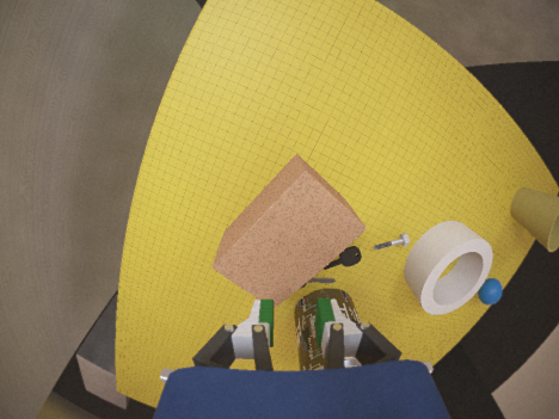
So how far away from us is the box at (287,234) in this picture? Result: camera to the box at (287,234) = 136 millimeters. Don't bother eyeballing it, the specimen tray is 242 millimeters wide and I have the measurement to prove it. 136 millimeters
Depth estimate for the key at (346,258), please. 198 millimeters
